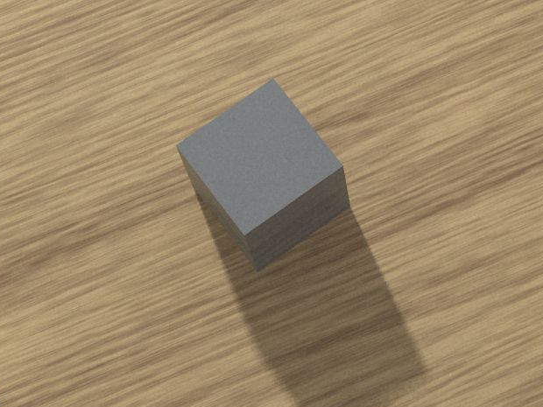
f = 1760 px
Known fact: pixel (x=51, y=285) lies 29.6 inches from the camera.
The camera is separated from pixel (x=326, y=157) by 27.8 inches.
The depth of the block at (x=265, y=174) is 27.8 inches.
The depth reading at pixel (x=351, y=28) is 30.7 inches.
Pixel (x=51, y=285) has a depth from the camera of 29.6 inches.
